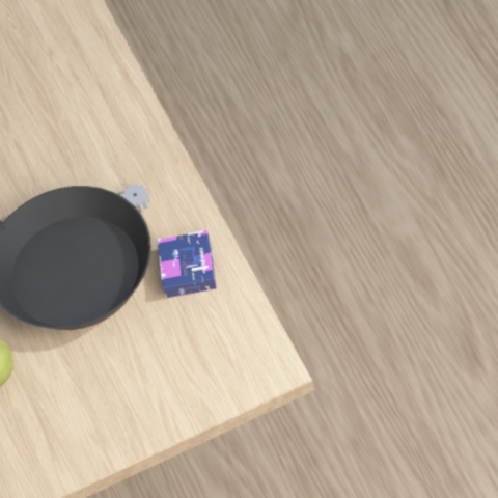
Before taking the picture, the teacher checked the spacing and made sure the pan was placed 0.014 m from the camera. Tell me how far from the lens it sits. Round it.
I think there's been a mix-up: it looks like 3.5 m, not 0.014 m.
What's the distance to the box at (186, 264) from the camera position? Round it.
about 3.4 m
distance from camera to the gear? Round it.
about 3.5 m
